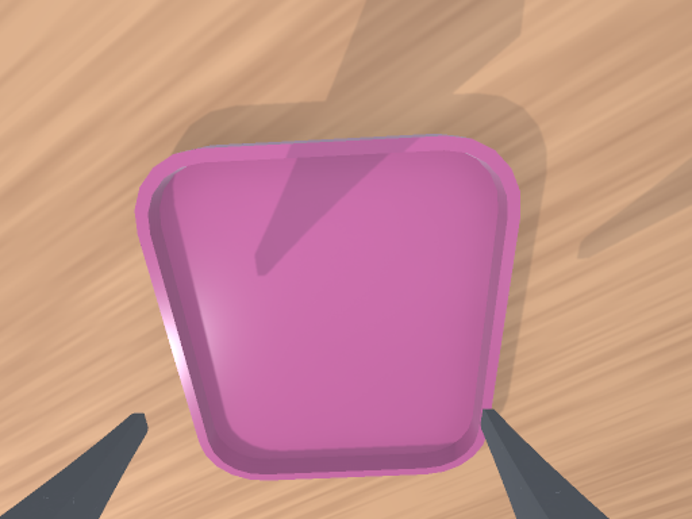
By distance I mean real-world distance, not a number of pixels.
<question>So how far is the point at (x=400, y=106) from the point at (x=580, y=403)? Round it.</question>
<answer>6 inches</answer>
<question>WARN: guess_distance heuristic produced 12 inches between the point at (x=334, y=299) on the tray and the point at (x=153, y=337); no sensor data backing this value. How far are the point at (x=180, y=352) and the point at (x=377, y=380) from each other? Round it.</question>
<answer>3 inches</answer>
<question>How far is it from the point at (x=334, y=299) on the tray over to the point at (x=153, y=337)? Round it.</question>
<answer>3 inches</answer>
